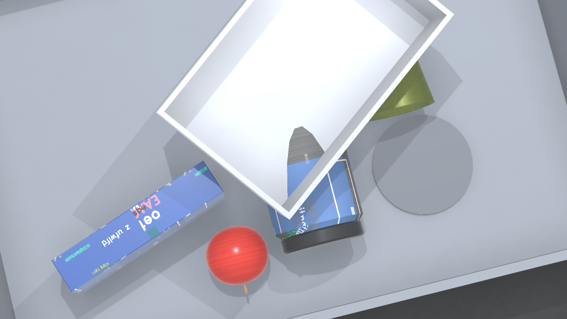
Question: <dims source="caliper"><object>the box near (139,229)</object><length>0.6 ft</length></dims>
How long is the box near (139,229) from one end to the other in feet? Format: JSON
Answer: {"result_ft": 0.6}

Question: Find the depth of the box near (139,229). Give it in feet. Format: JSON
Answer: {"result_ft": 5.3}

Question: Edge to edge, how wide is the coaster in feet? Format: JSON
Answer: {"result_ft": 0.4}

